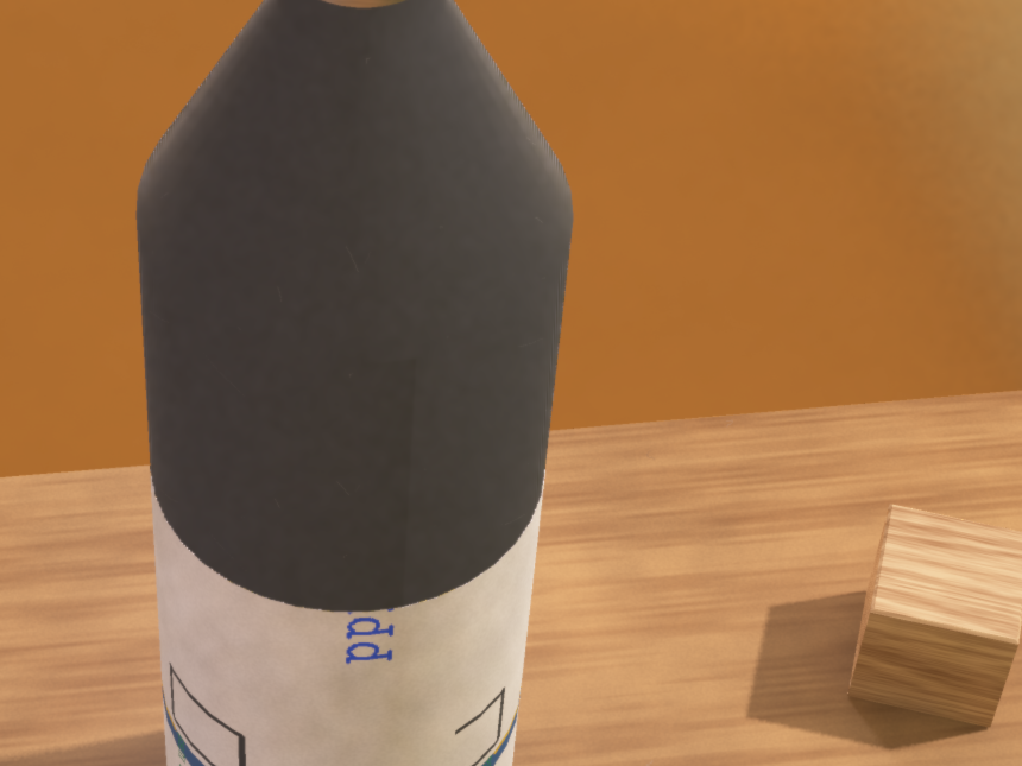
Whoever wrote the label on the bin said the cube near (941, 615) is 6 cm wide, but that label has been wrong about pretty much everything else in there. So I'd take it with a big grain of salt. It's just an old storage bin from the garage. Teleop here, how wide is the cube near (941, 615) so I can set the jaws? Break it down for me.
Depth ≈ 72.2 cm
Opposite edges: (866, 600), (1018, 632)
Span in pixels = √((1018 - 866)² + (632 - 600)²) = 155 px
Focal length ≈ 2700 px
Real span = depth · span in pixels / focal length = 72.2 · 155 / 2700 = 4.1 cm
